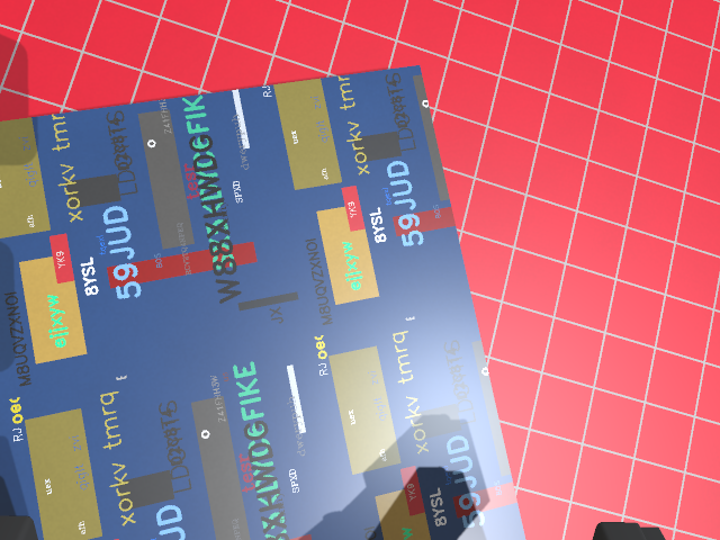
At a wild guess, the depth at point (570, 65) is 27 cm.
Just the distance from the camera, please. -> About 19.8 cm.
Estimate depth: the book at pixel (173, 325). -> 15.5 cm from the camera.
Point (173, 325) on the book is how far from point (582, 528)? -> 11.4 cm or so.
